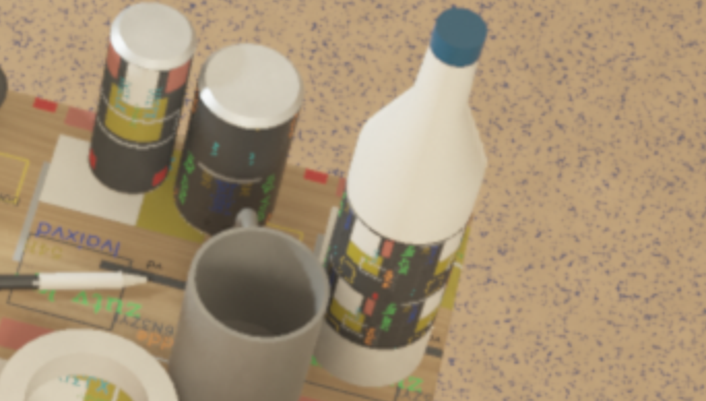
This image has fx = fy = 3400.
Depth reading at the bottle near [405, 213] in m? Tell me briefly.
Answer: About 1.97 meters from the camera.
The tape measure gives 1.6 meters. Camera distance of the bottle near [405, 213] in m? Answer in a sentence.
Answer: It's 1.6 meters, as stated.
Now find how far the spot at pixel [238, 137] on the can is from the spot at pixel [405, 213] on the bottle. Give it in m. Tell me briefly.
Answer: 0.12 meters
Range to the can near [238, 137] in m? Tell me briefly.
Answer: 1.68 meters from the camera.
